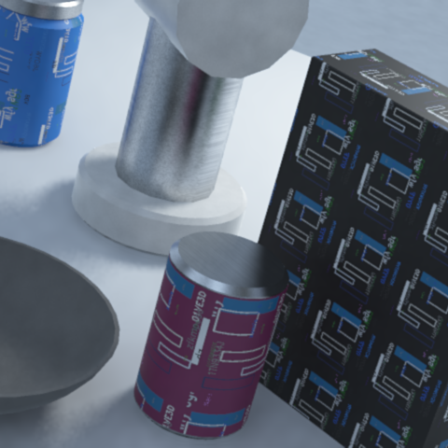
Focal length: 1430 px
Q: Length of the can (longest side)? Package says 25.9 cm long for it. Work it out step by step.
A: True size = 25.9 cm (given)
There's nothing to calculate: the length is 25.9 cm.
